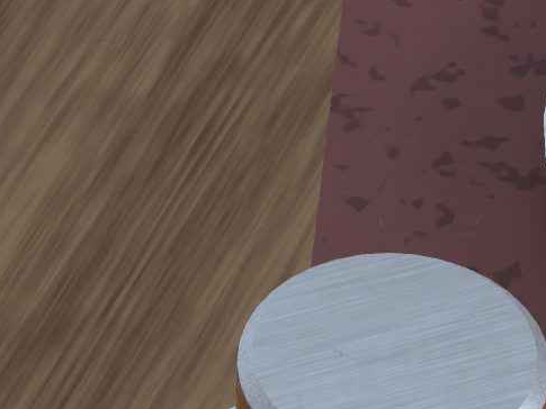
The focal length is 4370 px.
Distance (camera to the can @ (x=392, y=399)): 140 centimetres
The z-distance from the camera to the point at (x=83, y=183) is 301.2 centimetres.
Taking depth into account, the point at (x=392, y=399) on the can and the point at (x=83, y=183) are 162.3 centimetres apart.
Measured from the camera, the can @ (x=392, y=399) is 140 centimetres away.
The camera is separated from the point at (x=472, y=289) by 143.7 centimetres.
